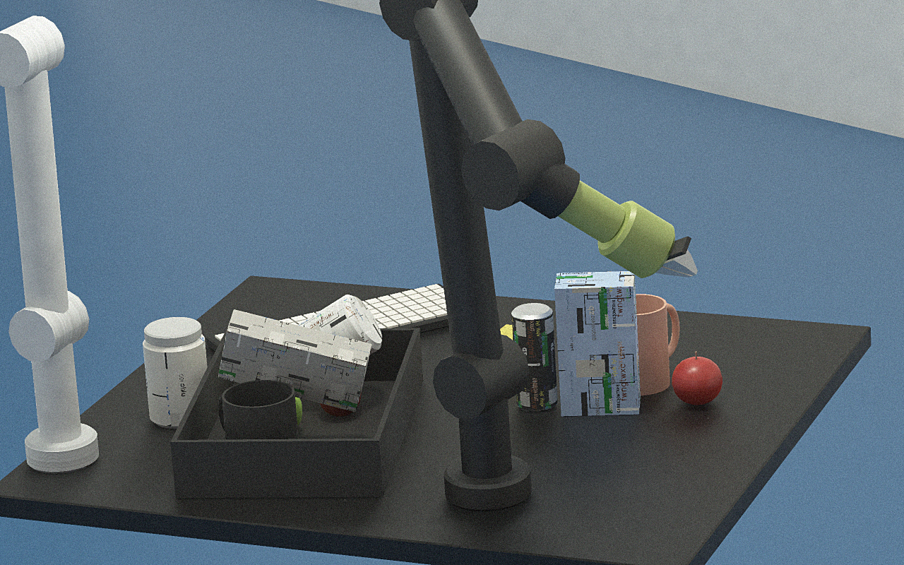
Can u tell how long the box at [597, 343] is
Roughly 0.18 metres

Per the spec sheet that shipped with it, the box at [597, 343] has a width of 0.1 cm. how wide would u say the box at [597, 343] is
Roughly 0.1 metres. The 0.1 cm figure must have the wrong number or unit.

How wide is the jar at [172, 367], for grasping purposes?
Roughly 0.08 metres

